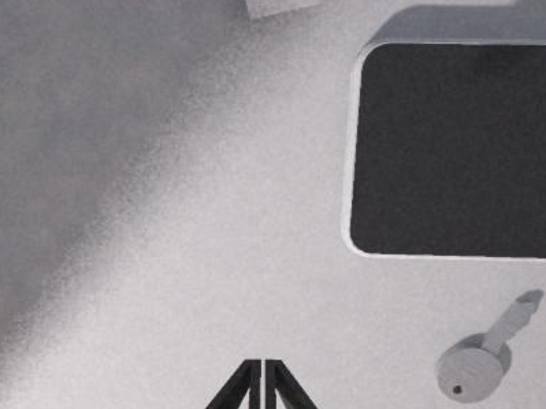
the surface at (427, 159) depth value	12.3 cm.
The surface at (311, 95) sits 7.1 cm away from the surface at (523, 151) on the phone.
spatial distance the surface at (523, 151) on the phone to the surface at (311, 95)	7.1 cm.
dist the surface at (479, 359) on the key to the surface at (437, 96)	10.1 cm.
